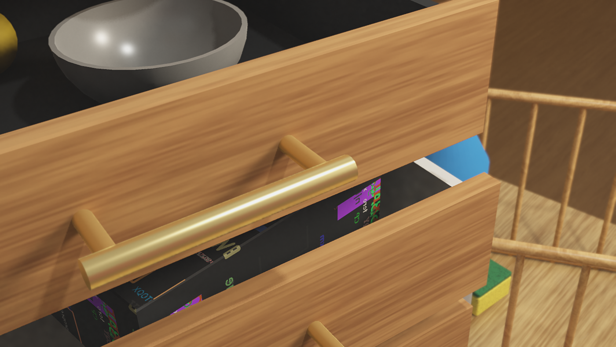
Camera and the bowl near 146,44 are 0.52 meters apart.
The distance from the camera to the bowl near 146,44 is 0.52 meters.
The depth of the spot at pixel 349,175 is 0.328 meters.
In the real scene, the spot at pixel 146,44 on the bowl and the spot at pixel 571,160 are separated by 0.625 meters, point to point.
